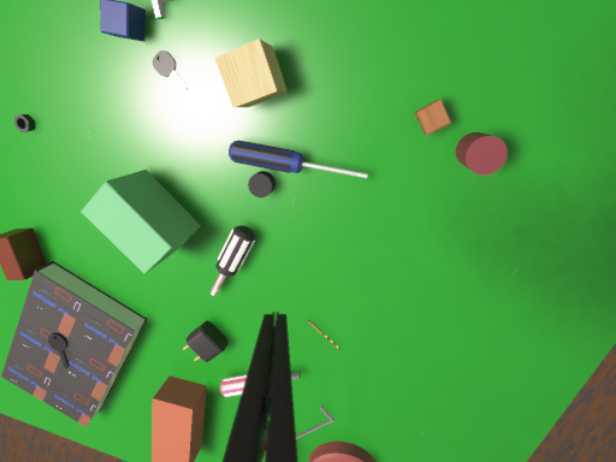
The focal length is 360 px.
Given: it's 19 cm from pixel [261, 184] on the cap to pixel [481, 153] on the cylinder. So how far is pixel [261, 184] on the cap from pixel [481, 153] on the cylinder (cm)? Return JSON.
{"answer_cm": 19}
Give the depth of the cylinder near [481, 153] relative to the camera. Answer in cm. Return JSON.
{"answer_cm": 28}
